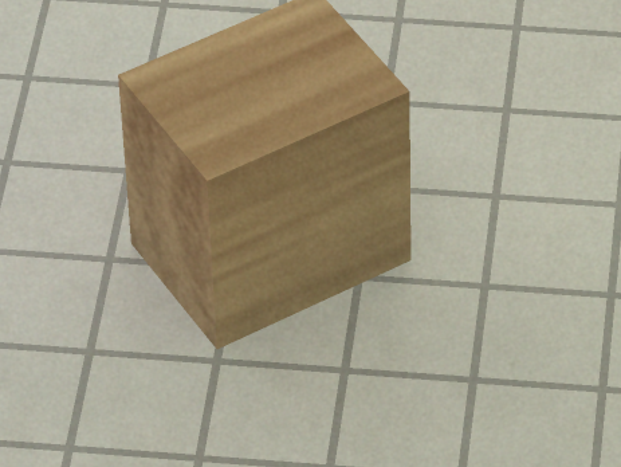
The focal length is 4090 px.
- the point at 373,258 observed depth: 61.5 centimeters
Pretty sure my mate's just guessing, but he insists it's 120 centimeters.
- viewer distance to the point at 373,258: 61.5 centimeters
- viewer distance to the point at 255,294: 60.5 centimeters
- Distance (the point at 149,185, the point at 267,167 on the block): 2.5 centimeters
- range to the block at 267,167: 58.8 centimeters
